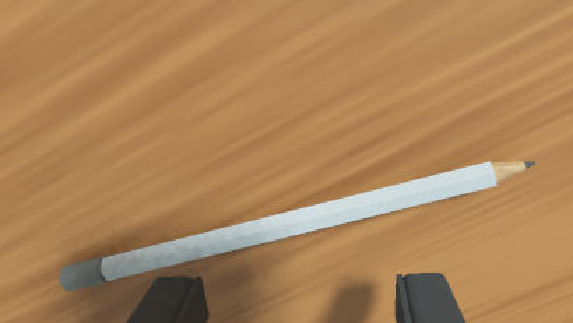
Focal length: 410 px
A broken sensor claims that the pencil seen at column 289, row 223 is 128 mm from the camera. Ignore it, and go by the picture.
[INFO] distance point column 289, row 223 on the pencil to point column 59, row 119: 60 mm
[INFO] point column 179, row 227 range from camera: 117 mm
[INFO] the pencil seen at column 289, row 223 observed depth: 106 mm
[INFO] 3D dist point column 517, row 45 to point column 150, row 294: 96 mm
